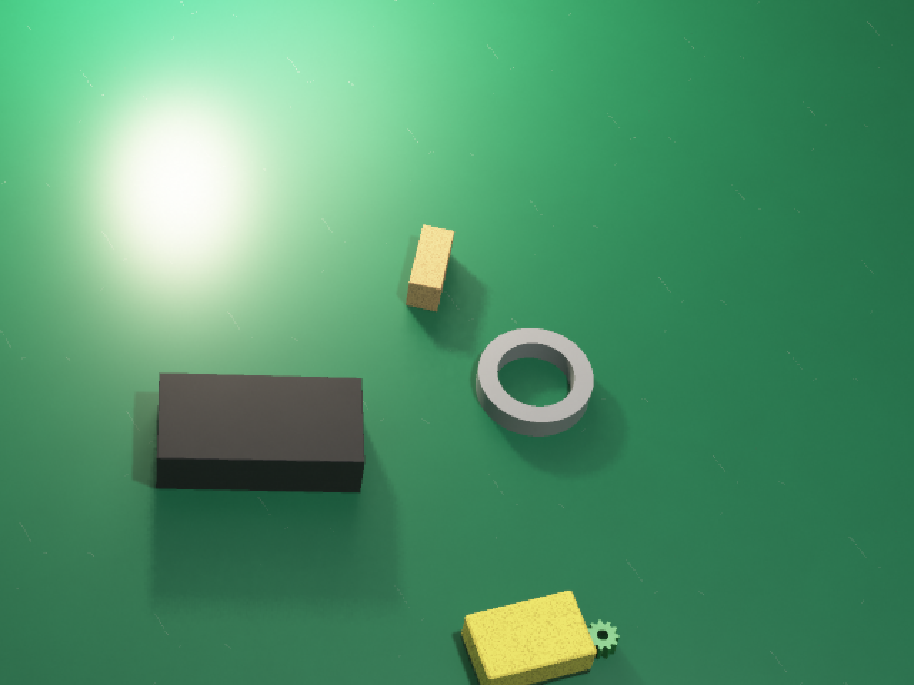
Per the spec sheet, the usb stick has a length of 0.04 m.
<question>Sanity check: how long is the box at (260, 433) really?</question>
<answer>About 0.19 m</answer>
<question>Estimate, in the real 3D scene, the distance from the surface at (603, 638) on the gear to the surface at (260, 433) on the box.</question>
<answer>About 0.37 m</answer>
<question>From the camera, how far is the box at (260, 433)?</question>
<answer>About 2.19 m</answer>
